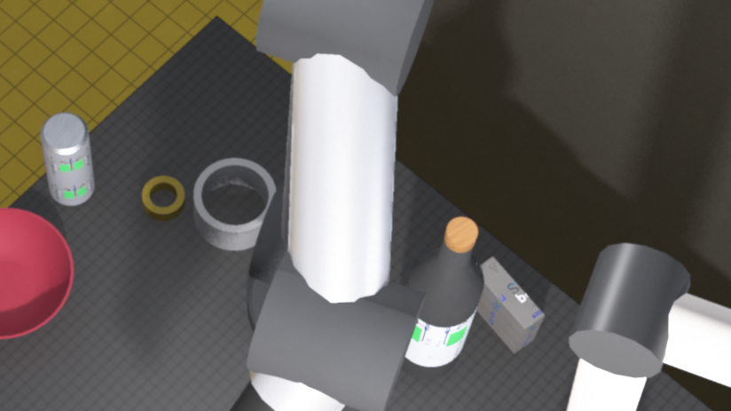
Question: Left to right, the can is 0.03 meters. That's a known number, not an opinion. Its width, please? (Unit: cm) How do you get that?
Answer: Physical size = 3.0 cm (your figure)
There's nothing to calculate: the width is 3.0 cm.
